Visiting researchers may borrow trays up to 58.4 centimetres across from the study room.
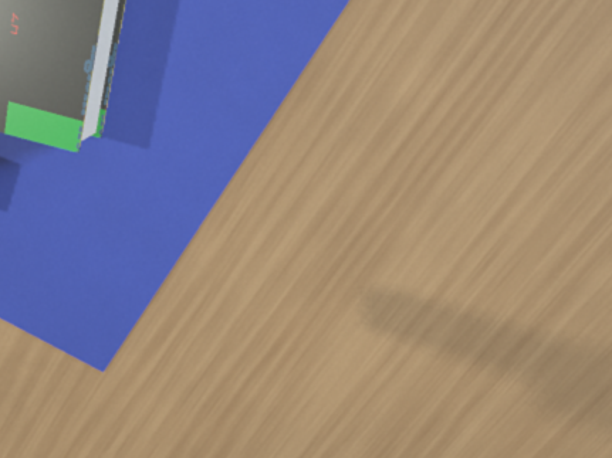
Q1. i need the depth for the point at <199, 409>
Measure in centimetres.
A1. Looks like 23.4 centimeters.

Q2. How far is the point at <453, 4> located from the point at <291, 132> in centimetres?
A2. 6.7 centimeters

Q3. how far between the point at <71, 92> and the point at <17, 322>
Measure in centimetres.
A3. The distance is about 10.1 centimeters.

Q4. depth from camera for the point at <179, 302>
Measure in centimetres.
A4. Around 21.8 centimeters.

